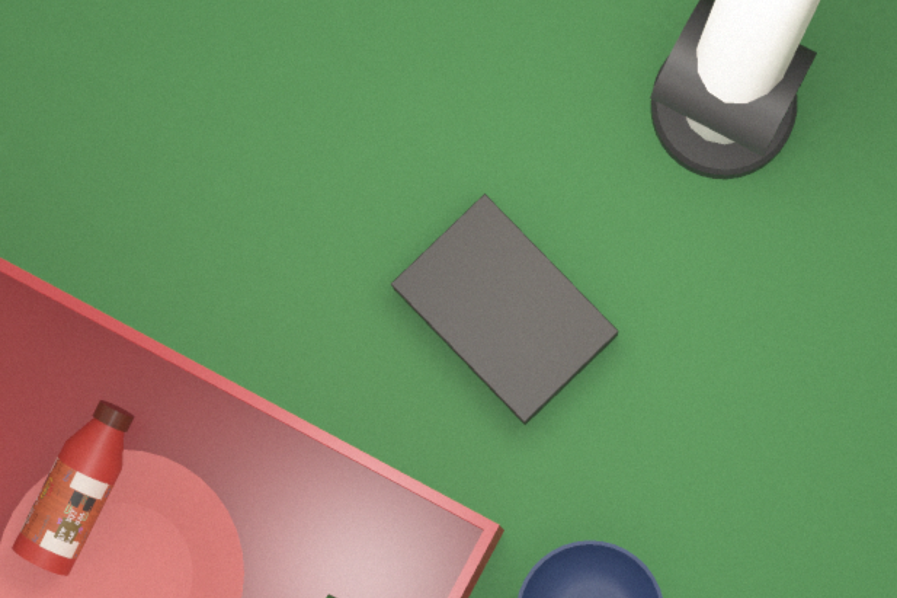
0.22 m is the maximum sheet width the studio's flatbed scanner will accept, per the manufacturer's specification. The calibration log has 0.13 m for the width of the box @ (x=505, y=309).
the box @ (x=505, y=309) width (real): 0.13 m
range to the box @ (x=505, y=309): 3.15 m
